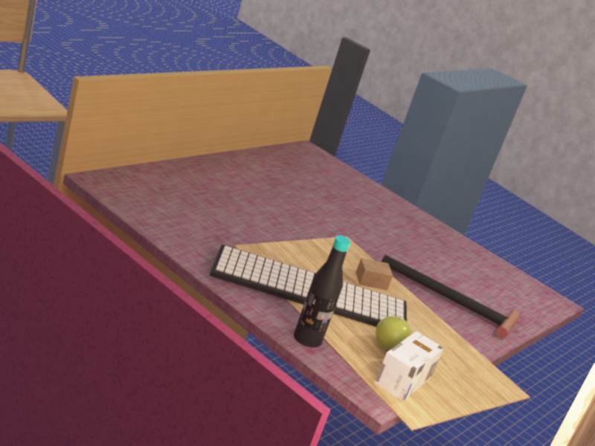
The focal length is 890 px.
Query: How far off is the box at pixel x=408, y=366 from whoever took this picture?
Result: 5.4 ft.
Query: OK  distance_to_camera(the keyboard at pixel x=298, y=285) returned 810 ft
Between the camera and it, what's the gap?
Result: 810 ft can't be right. It looks like about 6.3 ft.
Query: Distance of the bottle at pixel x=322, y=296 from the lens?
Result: 5.6 ft.
